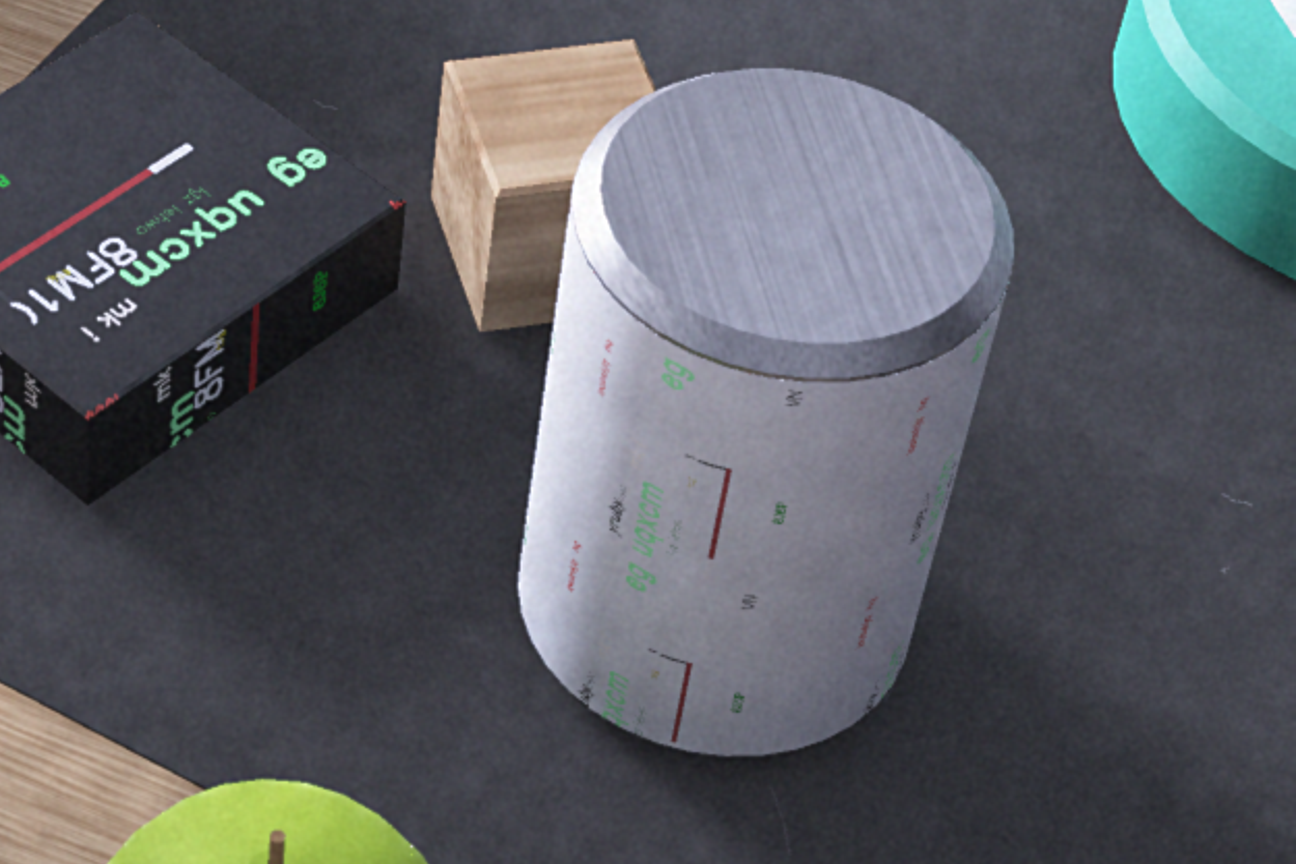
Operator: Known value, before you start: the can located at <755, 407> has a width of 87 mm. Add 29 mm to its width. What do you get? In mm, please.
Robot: 116
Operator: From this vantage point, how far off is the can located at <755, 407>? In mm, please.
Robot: 666
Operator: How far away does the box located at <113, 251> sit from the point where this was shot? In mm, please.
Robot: 813
